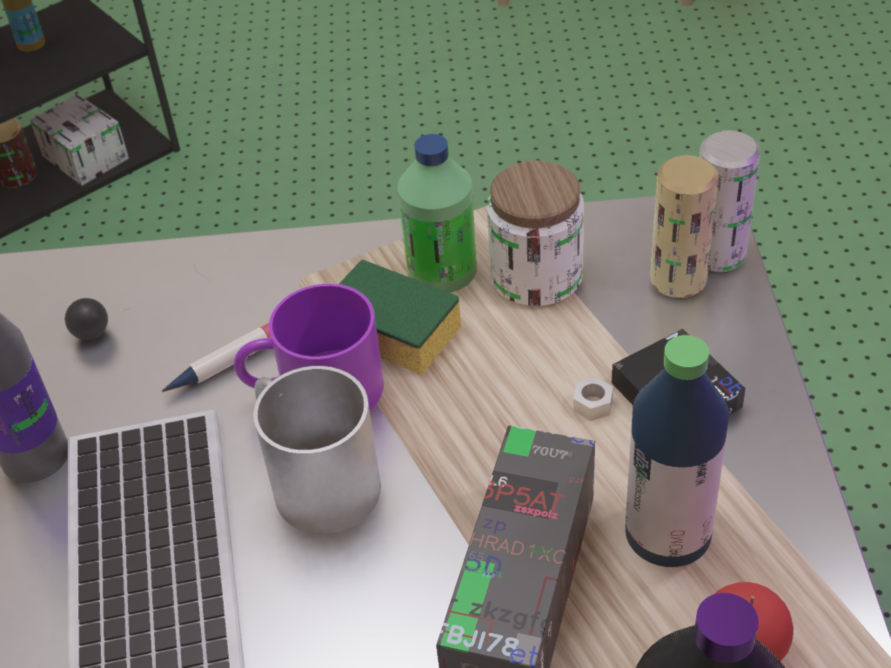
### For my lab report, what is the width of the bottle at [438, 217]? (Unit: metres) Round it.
Approximately 0.07 meters.

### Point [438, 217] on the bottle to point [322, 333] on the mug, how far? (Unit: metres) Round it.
Approximately 0.15 meters.

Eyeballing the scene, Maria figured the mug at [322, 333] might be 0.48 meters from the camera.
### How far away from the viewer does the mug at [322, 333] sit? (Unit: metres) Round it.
Approximately 1.19 meters.

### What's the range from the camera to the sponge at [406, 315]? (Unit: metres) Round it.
Approximately 1.18 meters.

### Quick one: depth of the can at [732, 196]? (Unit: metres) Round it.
Approximately 1.18 meters.

